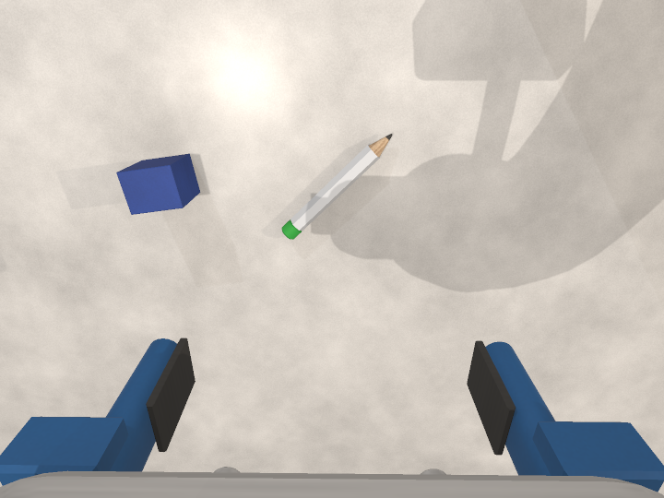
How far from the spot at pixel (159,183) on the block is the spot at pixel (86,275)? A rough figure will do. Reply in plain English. Going straight from the spot at pixel (159,183) on the block to the spot at pixel (86,275) covers 11 centimetres.
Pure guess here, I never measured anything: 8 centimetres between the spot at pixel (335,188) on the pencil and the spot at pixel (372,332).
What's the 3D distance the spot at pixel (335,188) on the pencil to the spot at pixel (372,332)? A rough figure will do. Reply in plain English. The 3D distance between the spot at pixel (335,188) on the pencil and the spot at pixel (372,332) comes to 12 centimetres.
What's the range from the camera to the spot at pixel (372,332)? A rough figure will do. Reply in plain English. Along the camera's viewing axis, the spot at pixel (372,332) is 30 centimetres out.
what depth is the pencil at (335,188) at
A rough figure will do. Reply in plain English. The pencil at (335,188) has a depth from the camera of 25 centimetres.
